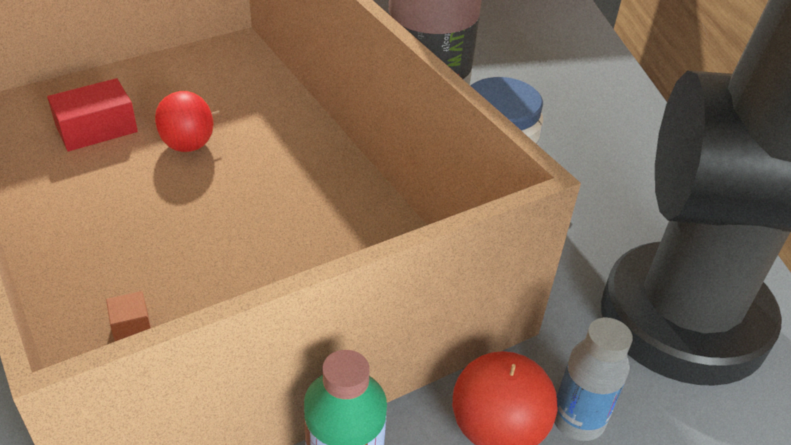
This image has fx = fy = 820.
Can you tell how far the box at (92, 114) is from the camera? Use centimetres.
86
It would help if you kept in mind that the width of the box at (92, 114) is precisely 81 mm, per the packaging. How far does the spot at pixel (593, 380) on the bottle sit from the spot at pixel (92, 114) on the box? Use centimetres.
57.3
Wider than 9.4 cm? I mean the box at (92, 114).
no
